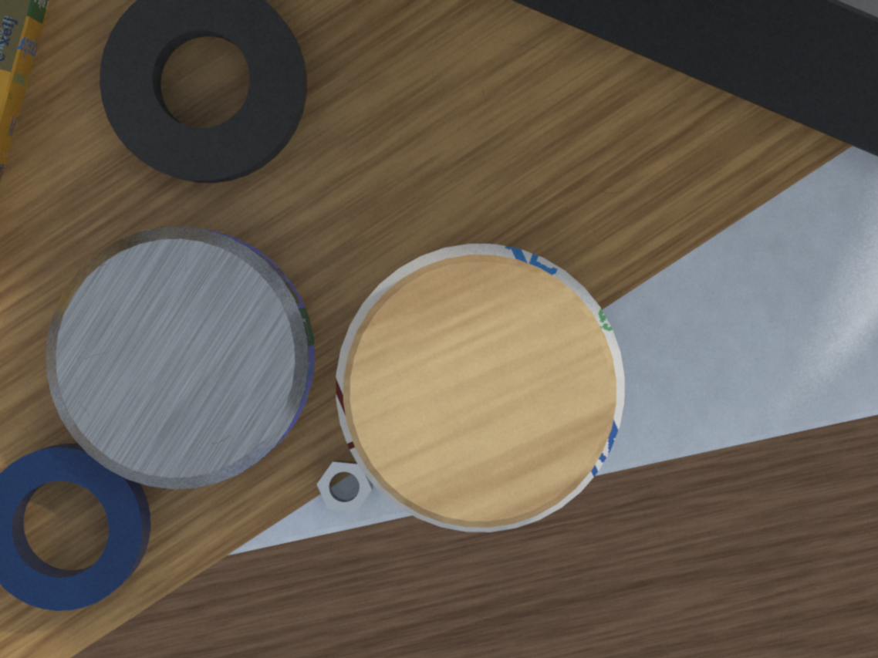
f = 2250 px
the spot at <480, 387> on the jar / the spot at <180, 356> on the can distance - 0.137m
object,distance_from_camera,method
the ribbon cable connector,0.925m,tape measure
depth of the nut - 0.749m
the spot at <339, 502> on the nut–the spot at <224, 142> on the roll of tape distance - 0.125m
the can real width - 0.086m
